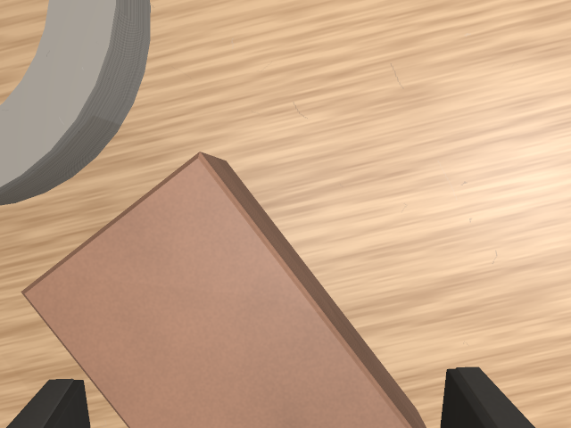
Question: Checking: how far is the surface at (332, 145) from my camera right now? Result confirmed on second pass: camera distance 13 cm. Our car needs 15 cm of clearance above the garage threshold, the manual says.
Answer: 13 cm

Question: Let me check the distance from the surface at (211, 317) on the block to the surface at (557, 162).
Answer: 10.5 cm

